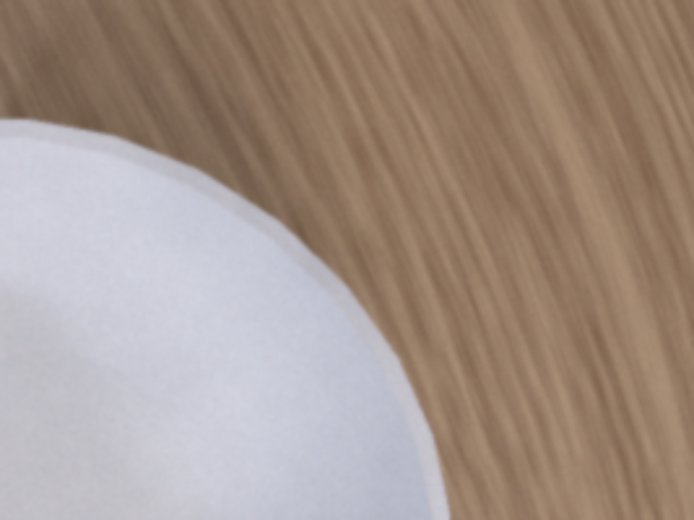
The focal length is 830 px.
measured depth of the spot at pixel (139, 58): 179mm.
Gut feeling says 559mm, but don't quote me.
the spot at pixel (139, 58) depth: 179mm.
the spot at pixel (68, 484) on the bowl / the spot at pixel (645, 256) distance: 149mm.
